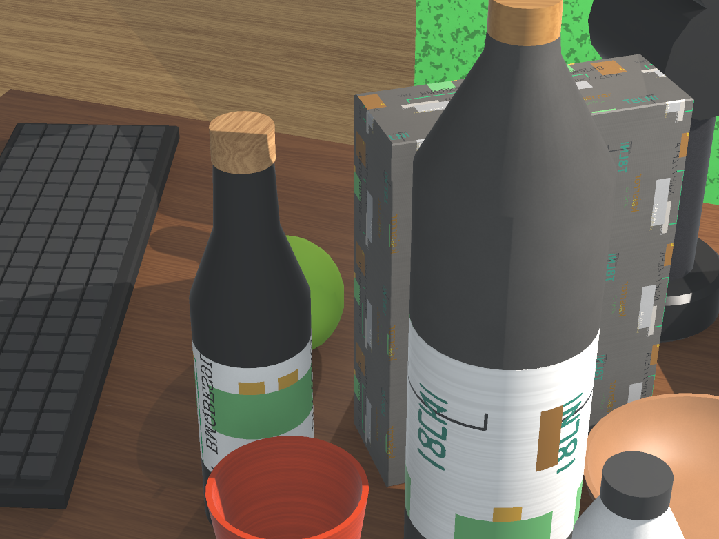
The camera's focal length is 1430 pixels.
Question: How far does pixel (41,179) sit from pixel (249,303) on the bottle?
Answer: About 423 millimeters, straight-line.

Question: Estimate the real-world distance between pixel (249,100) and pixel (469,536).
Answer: ~2477 millimeters

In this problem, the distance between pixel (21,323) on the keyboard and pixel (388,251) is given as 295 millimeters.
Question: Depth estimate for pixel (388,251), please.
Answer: Depth: 707 millimeters.

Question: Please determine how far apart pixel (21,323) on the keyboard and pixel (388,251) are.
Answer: Using the given value, 295 millimeters.

